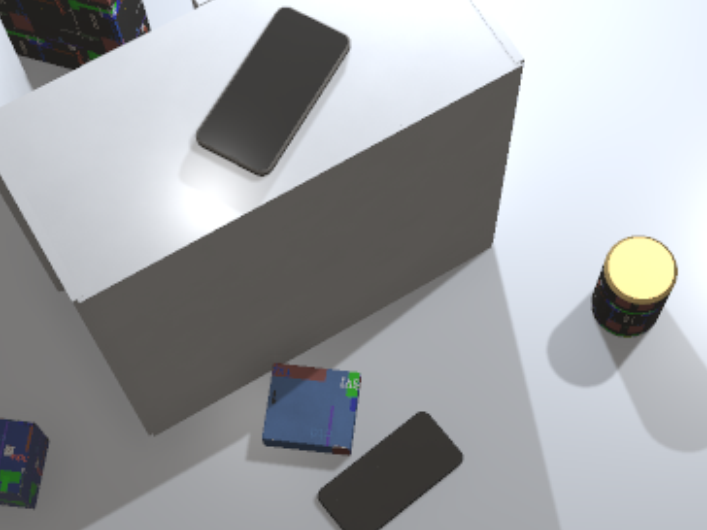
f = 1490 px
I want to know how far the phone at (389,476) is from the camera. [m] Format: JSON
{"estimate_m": 1.51}
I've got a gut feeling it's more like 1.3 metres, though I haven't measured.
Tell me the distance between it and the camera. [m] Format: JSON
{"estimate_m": 1.51}
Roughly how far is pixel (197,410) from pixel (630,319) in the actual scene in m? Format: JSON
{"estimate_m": 0.46}
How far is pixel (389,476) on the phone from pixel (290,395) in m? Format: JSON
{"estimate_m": 0.13}
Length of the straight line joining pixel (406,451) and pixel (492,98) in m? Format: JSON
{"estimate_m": 0.42}
